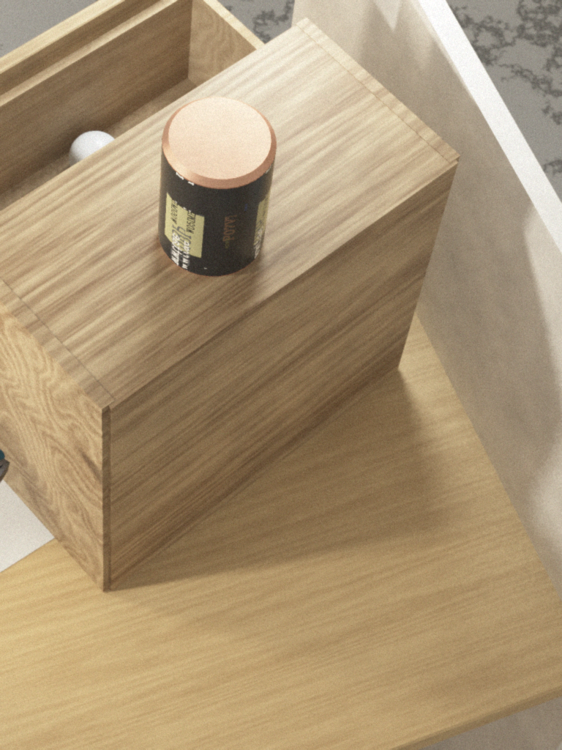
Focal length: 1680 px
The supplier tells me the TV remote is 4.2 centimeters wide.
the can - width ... 7.2 centimeters
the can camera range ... 106 centimeters
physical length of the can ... 12.6 centimeters
